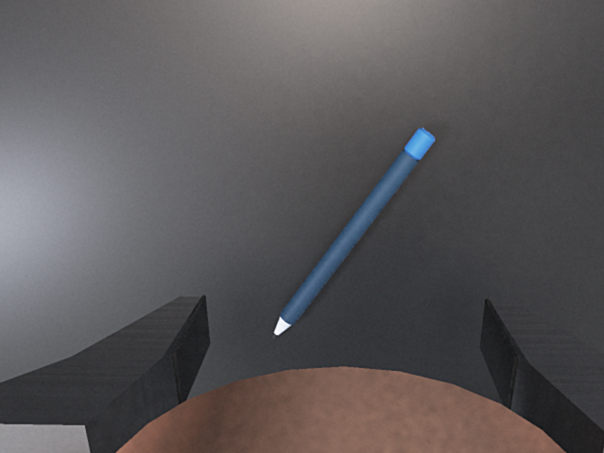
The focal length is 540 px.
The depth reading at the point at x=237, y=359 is 25.1 centimeters.
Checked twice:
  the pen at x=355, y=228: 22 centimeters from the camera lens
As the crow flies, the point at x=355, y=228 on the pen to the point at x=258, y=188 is 4.4 centimeters.
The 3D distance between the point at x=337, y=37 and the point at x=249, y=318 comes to 12.7 centimeters.
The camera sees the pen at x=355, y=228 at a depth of 22 centimeters.
